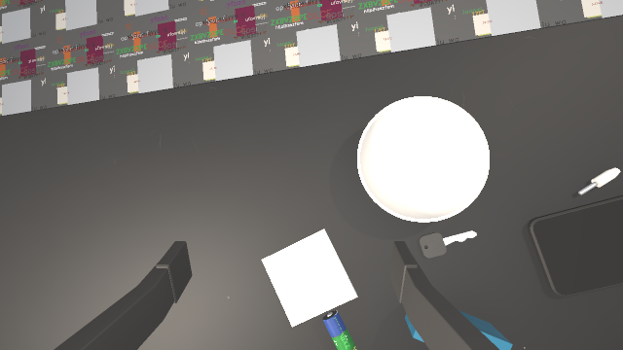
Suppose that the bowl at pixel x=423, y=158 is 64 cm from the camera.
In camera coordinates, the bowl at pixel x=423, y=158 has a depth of 64 cm.
